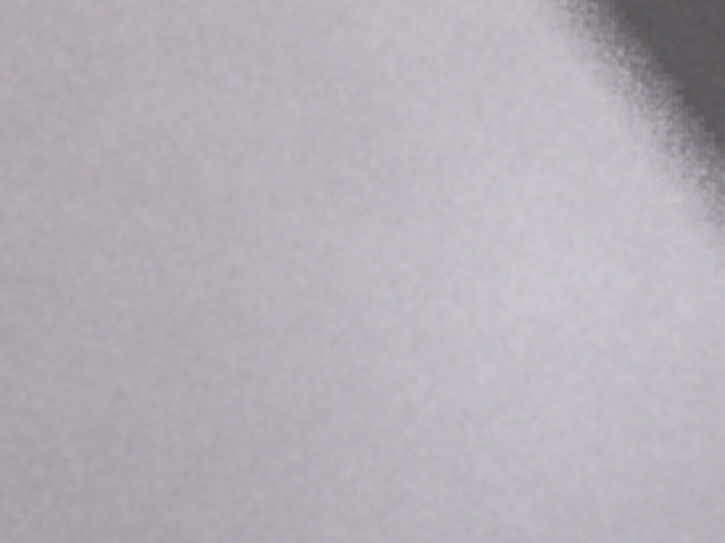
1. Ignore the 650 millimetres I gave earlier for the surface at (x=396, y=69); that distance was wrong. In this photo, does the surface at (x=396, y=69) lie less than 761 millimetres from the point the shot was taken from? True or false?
true
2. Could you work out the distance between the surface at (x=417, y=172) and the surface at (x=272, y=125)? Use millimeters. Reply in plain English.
Going straight from the surface at (x=417, y=172) to the surface at (x=272, y=125) covers 70 millimetres.
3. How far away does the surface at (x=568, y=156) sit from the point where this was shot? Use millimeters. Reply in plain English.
The surface at (x=568, y=156) has a depth from the camera of 620 millimetres.
